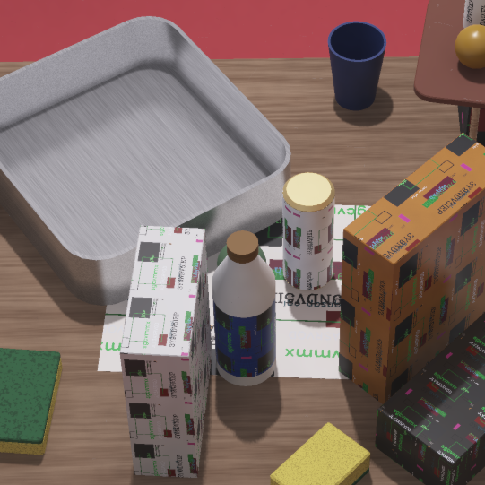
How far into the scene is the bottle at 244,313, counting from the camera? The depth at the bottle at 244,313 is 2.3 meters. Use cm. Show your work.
Distance ≈ 230.0 cm, as given
No estimate is needed, so the answer is 230.0 cm.
